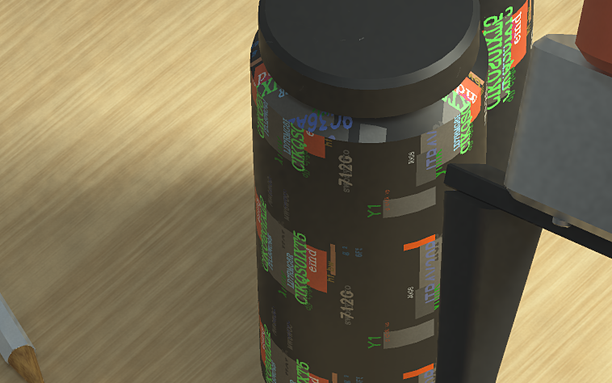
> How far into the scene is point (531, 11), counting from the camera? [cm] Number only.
117
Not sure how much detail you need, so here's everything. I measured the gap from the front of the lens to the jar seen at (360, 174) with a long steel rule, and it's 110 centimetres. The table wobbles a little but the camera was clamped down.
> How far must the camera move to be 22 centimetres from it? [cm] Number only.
88
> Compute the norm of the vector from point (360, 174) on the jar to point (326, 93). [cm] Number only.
3
